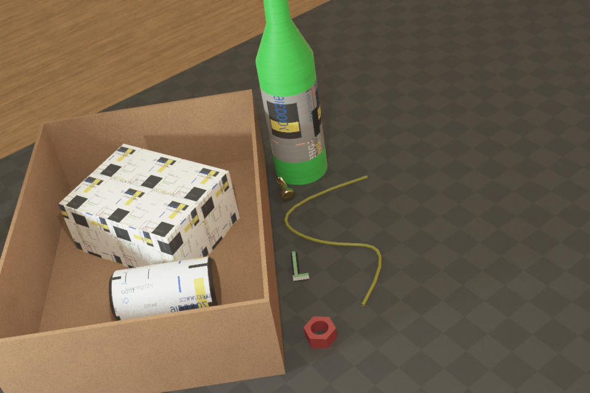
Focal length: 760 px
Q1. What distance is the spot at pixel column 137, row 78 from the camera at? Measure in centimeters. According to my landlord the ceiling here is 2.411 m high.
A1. 289.6 centimetres

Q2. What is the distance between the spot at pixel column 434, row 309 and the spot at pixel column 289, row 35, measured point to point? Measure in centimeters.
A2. 37.9 centimetres

